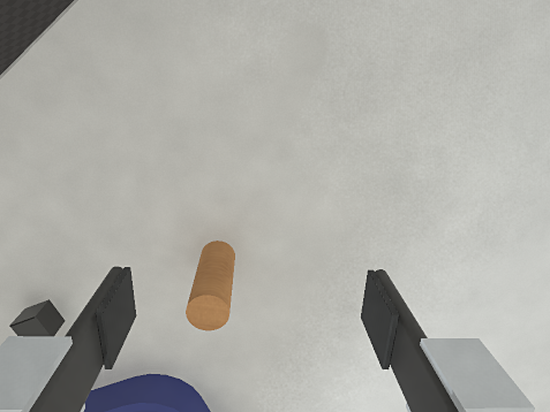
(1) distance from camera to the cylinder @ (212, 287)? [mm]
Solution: It's about 197mm away.
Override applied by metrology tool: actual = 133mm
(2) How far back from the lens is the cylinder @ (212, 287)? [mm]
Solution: It's 133mm, as stated.
